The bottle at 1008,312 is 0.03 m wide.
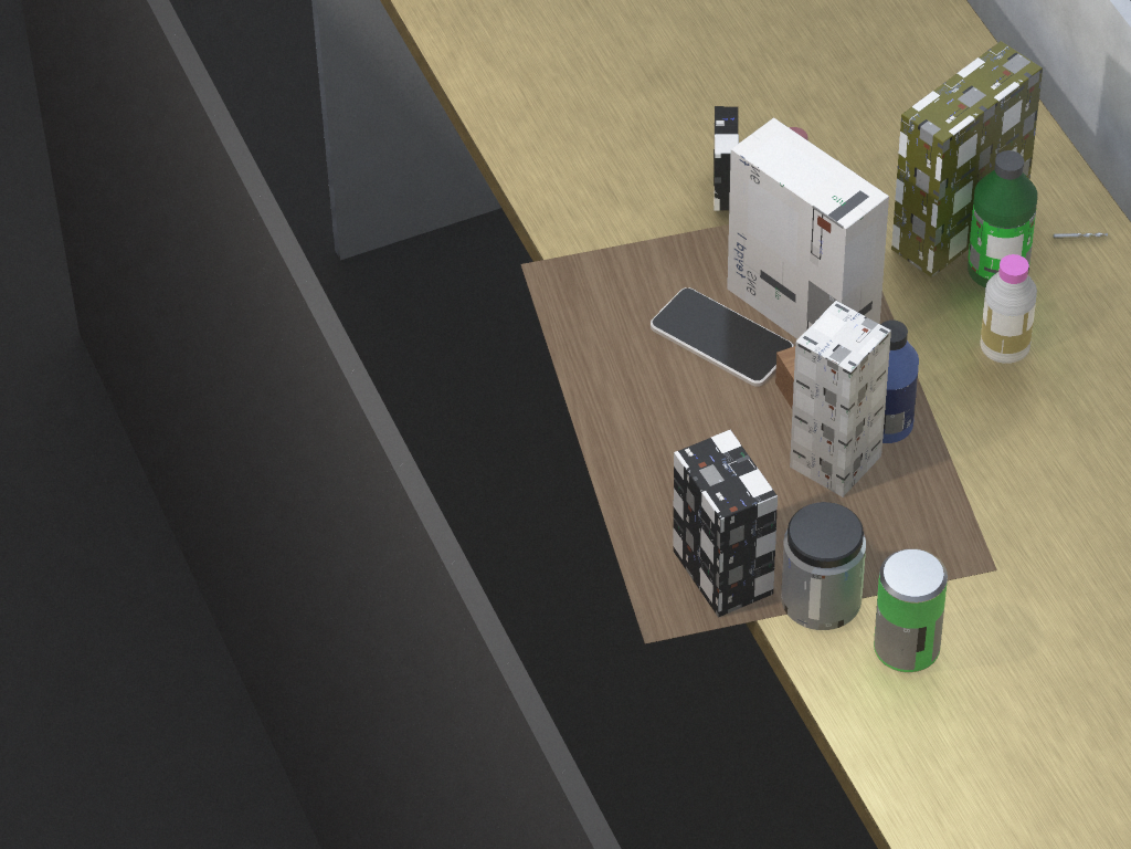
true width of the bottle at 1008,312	0.03 m
